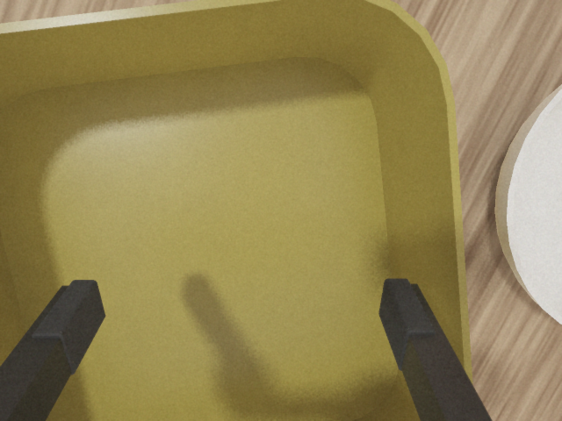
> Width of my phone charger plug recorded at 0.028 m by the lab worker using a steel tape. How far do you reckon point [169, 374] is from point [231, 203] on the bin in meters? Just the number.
0.109
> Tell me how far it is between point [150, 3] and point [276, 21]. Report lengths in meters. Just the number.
0.093
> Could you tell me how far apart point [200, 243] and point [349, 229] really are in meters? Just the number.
0.086
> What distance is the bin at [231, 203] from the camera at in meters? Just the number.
0.214
